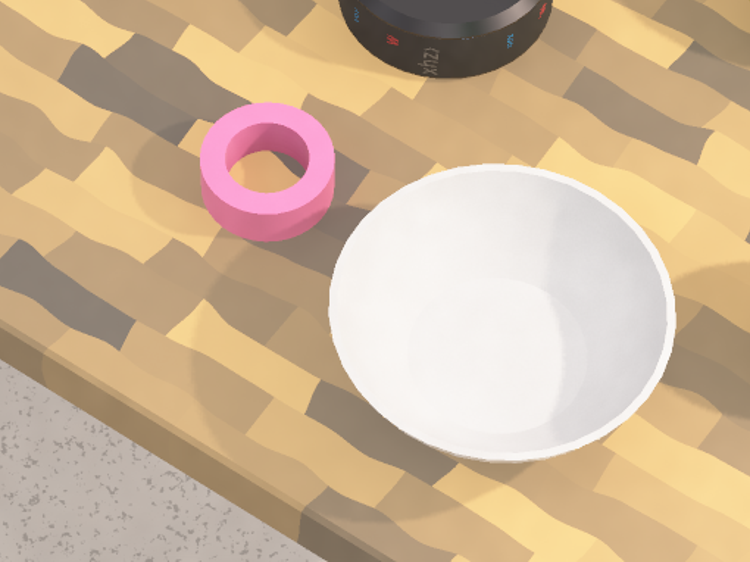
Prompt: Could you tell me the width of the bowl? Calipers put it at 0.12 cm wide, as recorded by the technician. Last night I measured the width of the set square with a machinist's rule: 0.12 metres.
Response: It looks closer to 0.12 metres, so I'd double-check that 0.12 cm.

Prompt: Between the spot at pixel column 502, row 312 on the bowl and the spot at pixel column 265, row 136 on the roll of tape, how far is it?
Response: It comes to 0.12 metres.

